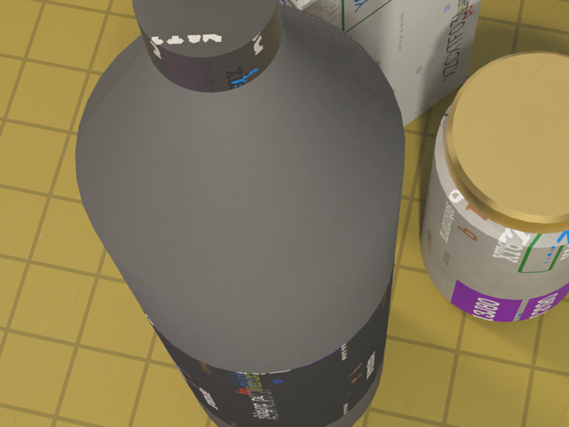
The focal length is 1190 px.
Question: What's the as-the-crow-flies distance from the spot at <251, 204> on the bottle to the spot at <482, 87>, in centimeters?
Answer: Approximately 17.9 centimeters.

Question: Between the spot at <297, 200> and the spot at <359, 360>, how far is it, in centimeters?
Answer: Approximately 14.6 centimeters.

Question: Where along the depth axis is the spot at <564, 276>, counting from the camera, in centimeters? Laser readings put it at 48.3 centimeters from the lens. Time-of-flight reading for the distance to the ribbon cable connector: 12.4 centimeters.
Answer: 48.3 centimeters.

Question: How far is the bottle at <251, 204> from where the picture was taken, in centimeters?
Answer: Approximately 28.2 centimeters.

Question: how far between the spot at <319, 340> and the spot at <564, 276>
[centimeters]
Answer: Approximately 16.3 centimeters.

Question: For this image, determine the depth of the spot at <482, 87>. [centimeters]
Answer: Approximately 43.8 centimeters.

